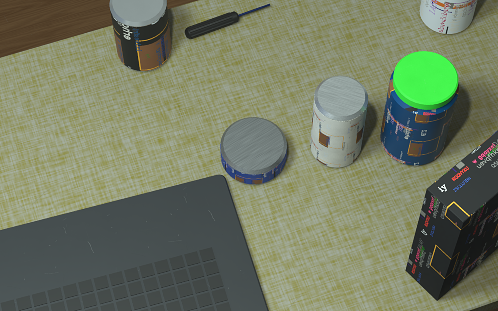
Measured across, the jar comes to 0.08 m.
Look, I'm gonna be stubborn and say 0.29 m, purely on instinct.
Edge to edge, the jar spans 0.08 m.
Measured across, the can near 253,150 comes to 0.08 m.
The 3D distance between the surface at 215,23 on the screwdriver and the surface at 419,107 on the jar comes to 0.35 m.
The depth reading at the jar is 1.43 m.
